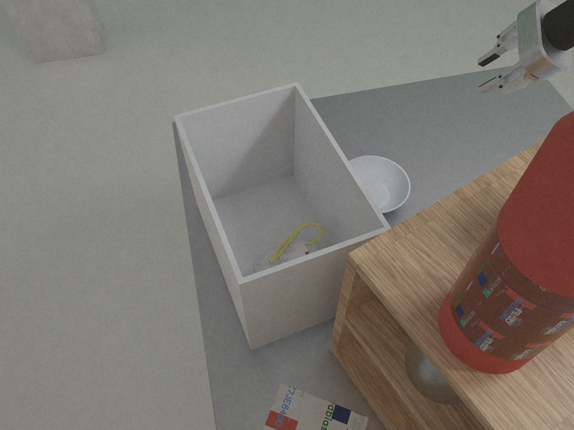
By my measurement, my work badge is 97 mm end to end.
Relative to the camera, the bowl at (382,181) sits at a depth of 905 mm.
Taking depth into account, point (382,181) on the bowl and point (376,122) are 164 mm apart.
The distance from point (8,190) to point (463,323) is 1762 mm.
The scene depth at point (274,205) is 877 mm.
